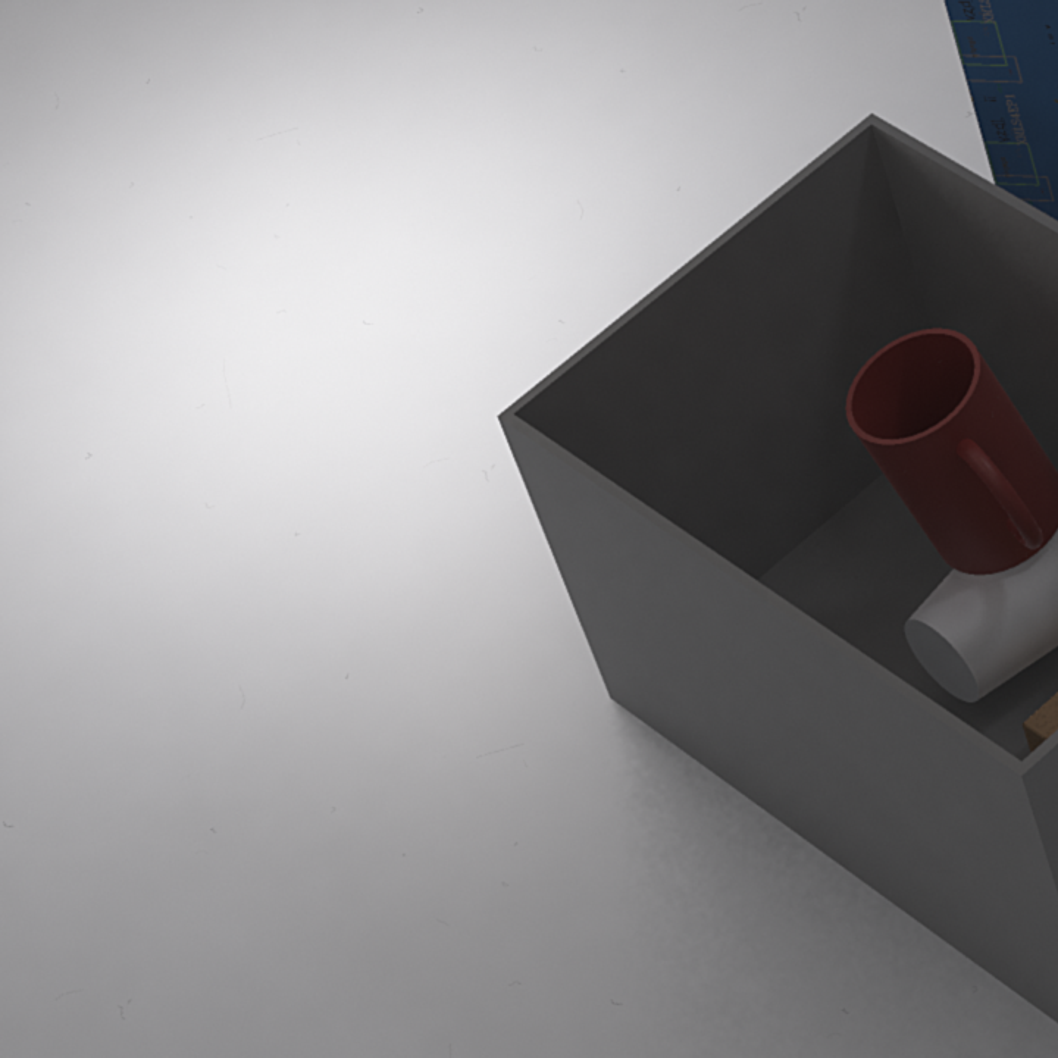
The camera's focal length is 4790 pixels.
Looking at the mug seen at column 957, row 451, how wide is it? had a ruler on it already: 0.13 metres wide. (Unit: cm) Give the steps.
Real size ≈ 13.0 cm (given)
No estimate is needed, so the answer is 13.0 cm.
